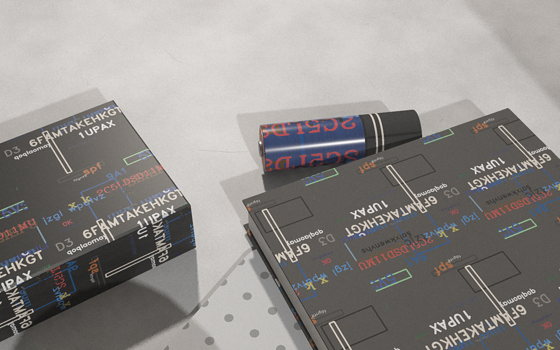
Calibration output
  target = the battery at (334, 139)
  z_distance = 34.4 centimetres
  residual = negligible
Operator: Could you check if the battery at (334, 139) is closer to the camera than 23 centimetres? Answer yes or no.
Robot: No.
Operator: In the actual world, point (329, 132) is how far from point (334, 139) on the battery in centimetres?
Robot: 0.4 centimetres.
